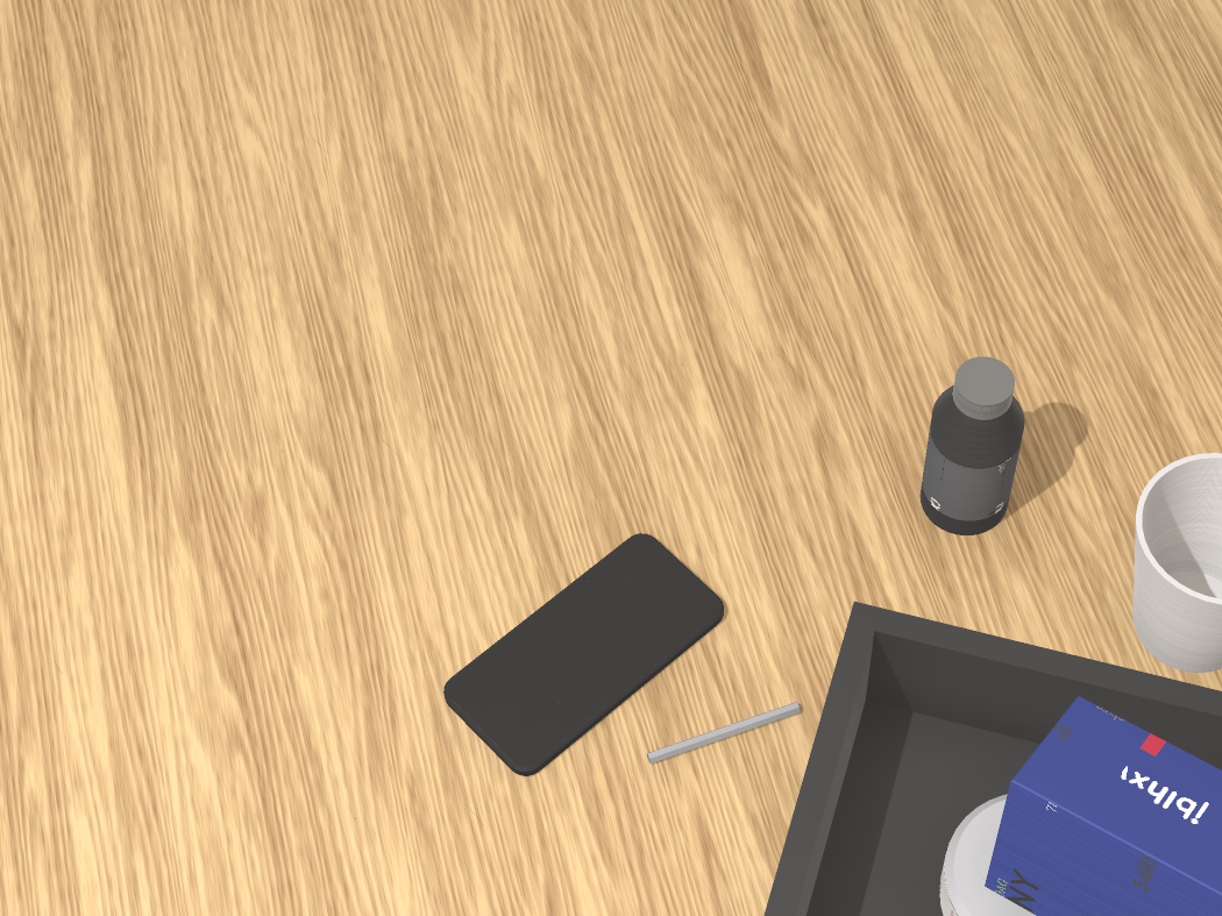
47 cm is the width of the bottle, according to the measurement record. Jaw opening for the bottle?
It looks closer to 47mm, so I'd double-check that 47 cm.

